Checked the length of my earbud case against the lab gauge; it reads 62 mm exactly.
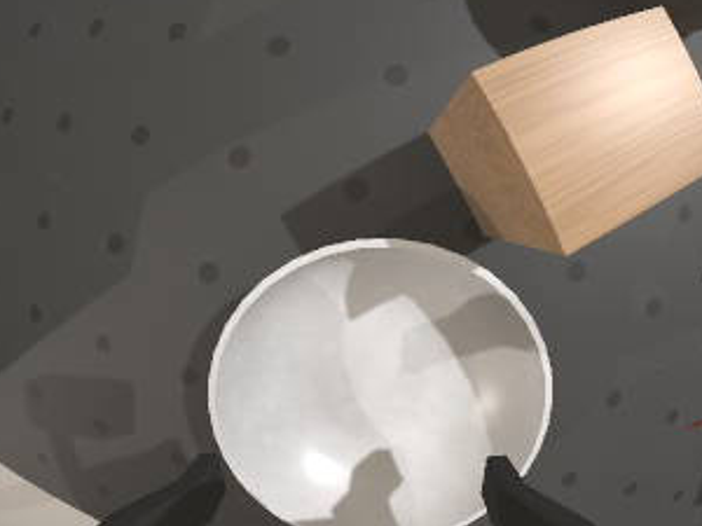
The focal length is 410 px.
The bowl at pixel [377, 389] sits 181 mm from the camera.
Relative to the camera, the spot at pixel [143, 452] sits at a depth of 198 mm.
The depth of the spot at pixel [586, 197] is 92 mm.
